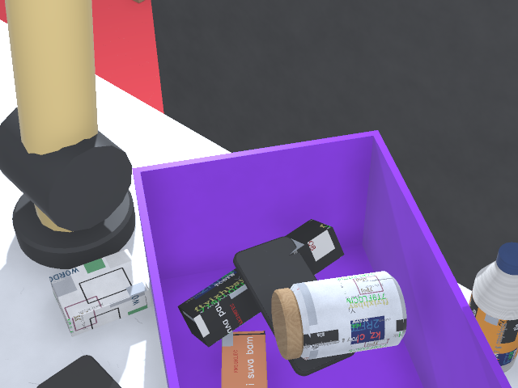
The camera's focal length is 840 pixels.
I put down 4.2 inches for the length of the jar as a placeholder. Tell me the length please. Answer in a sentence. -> The longest visible dimension of the jar is 4.9 inches.
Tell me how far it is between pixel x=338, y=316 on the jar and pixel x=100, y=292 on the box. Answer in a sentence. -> In the real scene, pixel x=338, y=316 on the jar and pixel x=100, y=292 on the box are separated by 11.5 inches, point to point.
